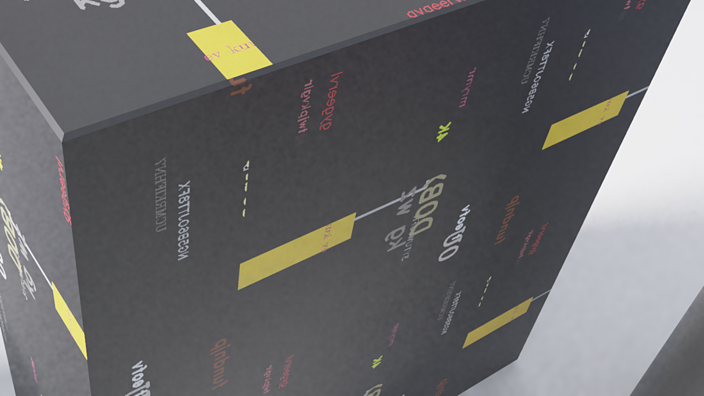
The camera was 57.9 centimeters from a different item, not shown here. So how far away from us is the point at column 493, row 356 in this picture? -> Around 32.7 centimeters.
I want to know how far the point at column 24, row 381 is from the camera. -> 25.7 centimeters or so.
